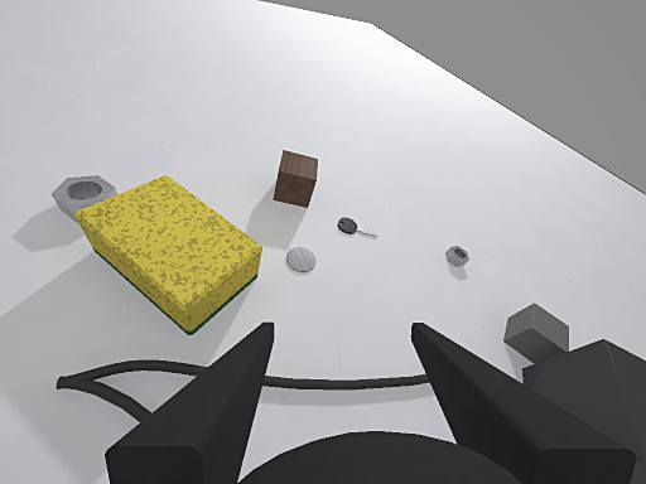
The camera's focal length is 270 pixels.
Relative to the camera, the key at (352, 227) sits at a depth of 0.28 m.
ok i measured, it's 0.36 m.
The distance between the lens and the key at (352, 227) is 0.36 m.
